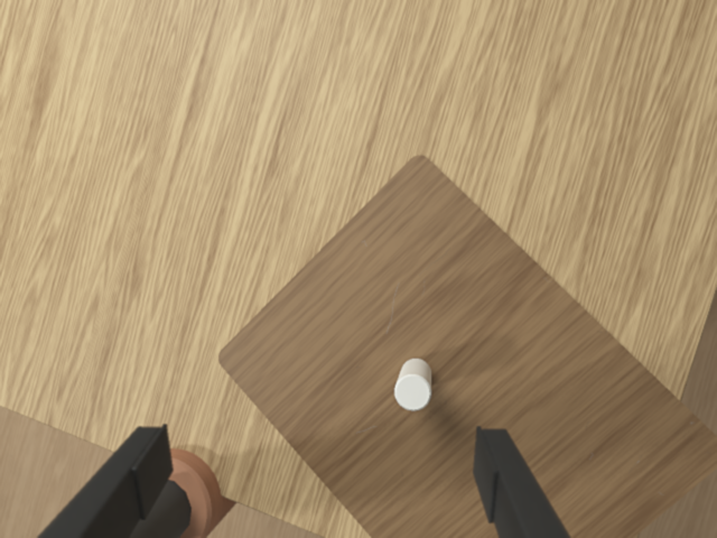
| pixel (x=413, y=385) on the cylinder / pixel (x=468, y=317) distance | 89mm |
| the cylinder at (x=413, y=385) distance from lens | 317mm |
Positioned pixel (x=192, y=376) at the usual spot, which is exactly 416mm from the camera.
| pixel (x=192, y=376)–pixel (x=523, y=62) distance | 397mm |
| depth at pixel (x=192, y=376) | 416mm |
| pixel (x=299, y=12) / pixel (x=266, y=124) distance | 104mm |
